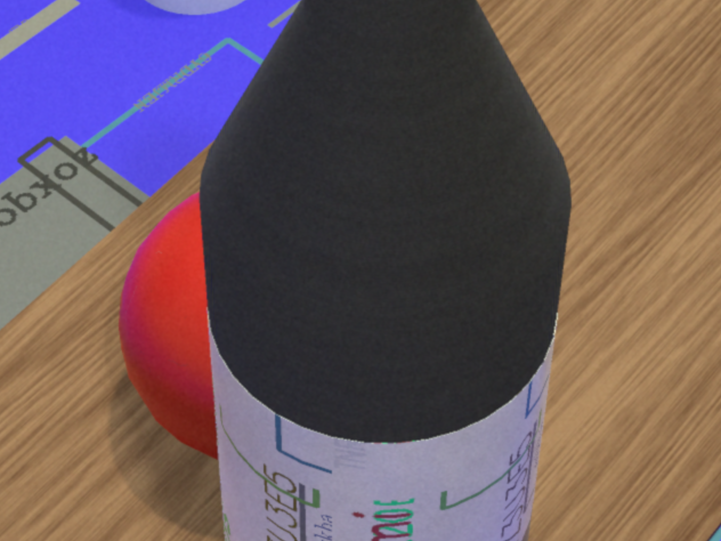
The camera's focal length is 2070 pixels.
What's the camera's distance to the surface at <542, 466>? Maybe 23.8 inches.
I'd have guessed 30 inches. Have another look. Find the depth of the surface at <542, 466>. Estimated at 23.8 inches.
